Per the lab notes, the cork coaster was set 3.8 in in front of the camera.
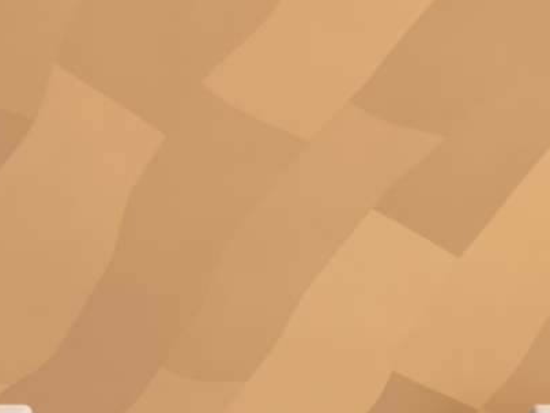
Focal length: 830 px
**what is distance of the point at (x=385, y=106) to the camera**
8.5 in

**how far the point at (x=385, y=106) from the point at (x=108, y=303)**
3.9 in

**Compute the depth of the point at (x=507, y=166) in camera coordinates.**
8.8 in

